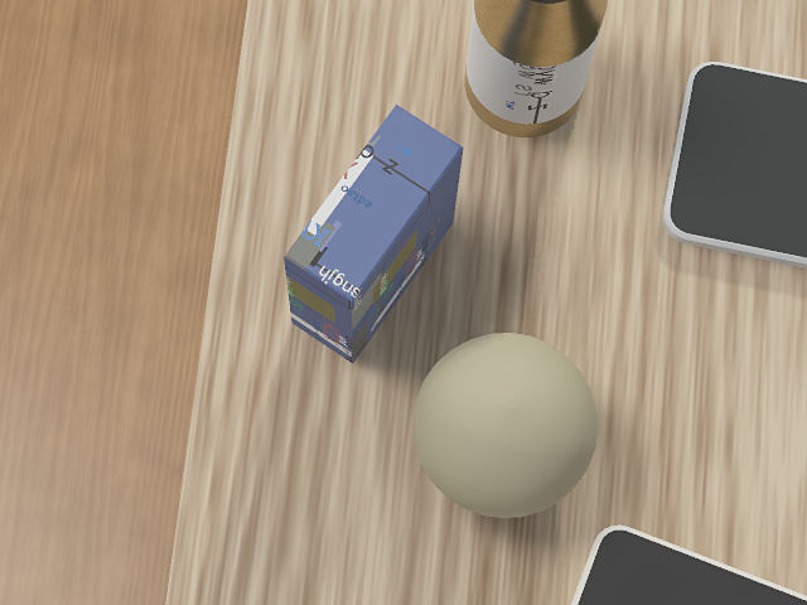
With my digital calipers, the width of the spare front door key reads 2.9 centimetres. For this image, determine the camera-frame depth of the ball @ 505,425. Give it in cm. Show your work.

Physical size ≈ 6.6 cm
Edges: (440, 360), (571, 491)
Size in pixels = √((571 − 440)² + (491 − 360)²) = 185 px
Focal length ≈ 2010 px
Depth = focal length × physical size ÷ size in pixels = 2010 × 6.6 ÷ 185 = 71.7 cm
